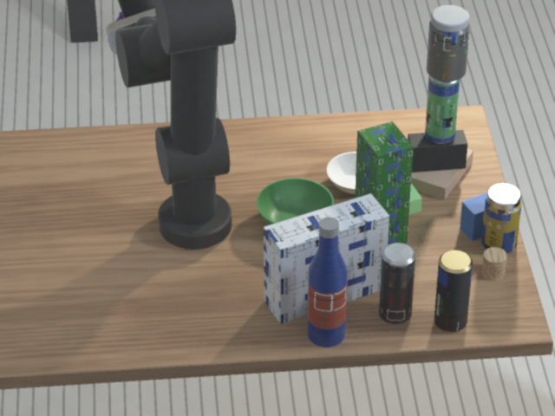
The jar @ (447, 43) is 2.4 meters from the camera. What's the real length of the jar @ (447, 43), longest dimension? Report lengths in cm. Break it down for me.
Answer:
Depth ≈ 240.0 cm, as given
Edges: (445, 82), (450, 5)
Size in the image = √((450 - 445)² + (82 - 5)²) = 77 px
Focal length ≈ 1770 px
Actual size = depth · size in the image / focal length = 240.0 · 77 / 1770 = 10.4 cm
